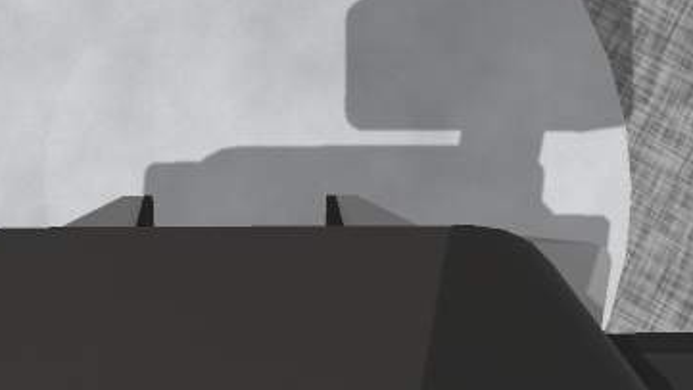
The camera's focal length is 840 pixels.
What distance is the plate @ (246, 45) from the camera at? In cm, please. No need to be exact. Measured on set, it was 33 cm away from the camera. 33 cm
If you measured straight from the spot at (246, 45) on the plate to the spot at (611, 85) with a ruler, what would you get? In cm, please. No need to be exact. approximately 14 cm
